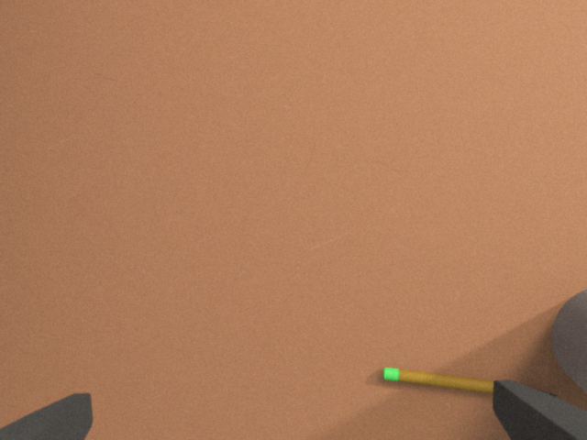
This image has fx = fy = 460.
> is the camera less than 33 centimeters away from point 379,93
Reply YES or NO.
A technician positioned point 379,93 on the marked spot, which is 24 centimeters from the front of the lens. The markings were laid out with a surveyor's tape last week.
YES
